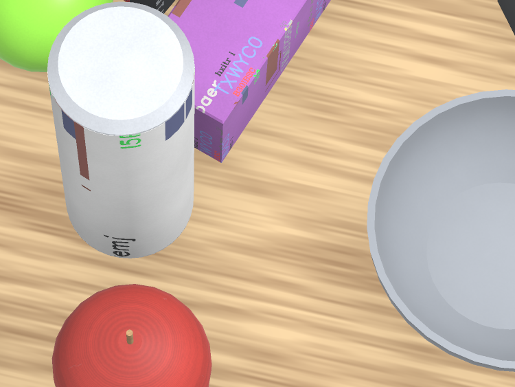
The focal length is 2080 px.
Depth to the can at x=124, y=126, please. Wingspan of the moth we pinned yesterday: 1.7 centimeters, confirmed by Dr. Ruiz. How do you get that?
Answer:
True span ≈ 5.2 cm
Endpoints: (55, 129), (193, 129)
Apparent span = 193 - 55 = 138 px
Depth = focal length × true span / apparent span = 2080 × 5.2 / 138 = 78.4 cm
